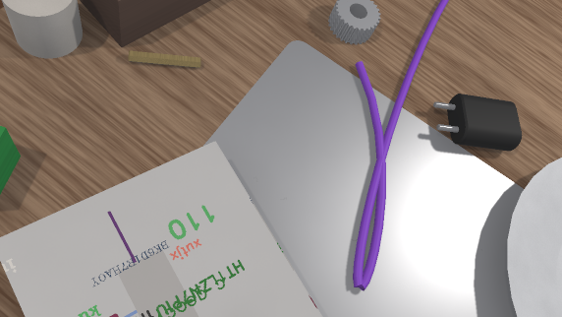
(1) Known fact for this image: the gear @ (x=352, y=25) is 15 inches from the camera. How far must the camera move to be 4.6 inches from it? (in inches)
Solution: 10.4 inches
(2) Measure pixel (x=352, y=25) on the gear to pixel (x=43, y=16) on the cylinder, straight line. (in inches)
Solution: ~8.4 inches
